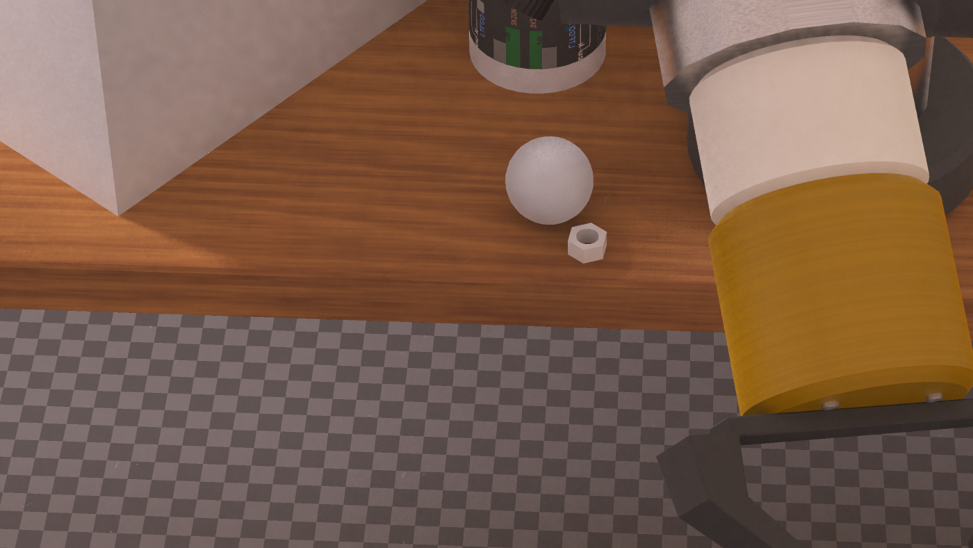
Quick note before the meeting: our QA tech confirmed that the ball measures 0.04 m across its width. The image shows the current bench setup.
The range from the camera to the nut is 1.47 m.
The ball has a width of 0.04 m.
